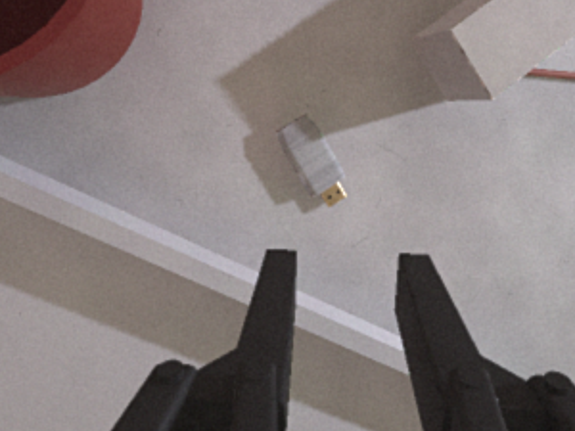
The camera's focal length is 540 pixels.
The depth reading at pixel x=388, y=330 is 21.7 centimetres.
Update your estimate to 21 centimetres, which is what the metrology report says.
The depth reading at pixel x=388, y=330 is 21 centimetres.
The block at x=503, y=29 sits 16.2 centimetres from the camera.
